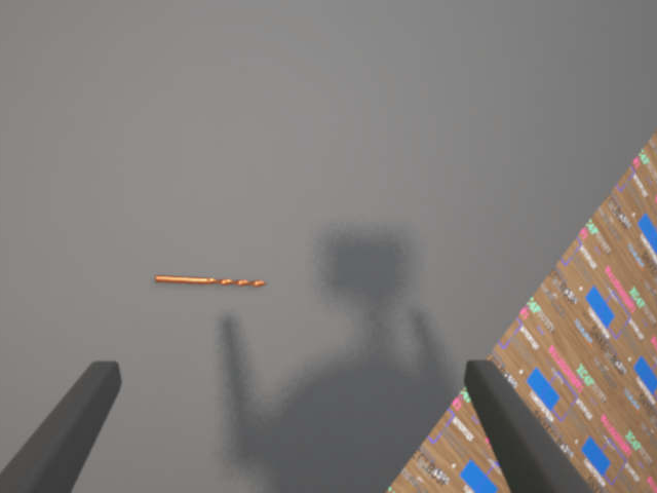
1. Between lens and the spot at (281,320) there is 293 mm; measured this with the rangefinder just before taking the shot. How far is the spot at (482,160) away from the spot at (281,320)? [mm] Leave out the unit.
193
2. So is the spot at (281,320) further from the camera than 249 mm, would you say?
Yep.
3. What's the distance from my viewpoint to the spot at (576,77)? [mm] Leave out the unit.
401
